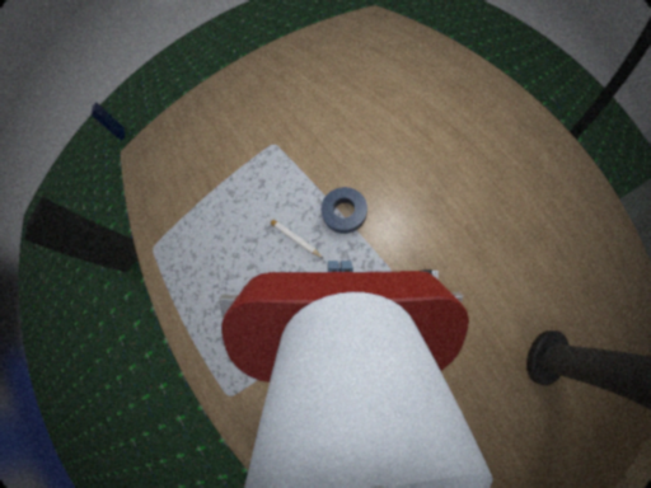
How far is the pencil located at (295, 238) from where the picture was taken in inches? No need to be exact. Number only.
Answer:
14
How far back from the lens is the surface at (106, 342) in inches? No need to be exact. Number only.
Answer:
50
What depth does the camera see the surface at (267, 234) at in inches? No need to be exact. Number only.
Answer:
15
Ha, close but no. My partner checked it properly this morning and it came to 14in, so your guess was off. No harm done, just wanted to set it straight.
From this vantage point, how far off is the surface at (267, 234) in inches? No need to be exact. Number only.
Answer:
14
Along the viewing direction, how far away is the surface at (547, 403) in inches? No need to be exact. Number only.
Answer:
9
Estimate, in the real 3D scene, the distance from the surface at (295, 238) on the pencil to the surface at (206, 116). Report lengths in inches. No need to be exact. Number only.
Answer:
15
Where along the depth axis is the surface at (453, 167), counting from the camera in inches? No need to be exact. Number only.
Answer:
14
